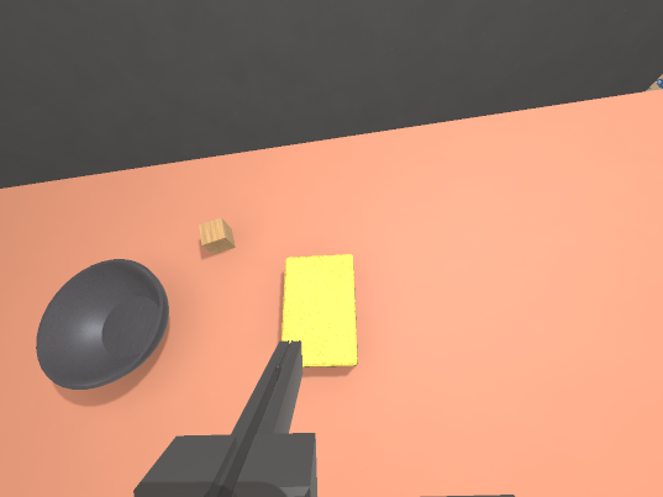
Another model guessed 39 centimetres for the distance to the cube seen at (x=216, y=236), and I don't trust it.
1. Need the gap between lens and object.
29.3 centimetres
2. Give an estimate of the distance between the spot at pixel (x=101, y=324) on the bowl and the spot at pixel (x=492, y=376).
36.9 centimetres
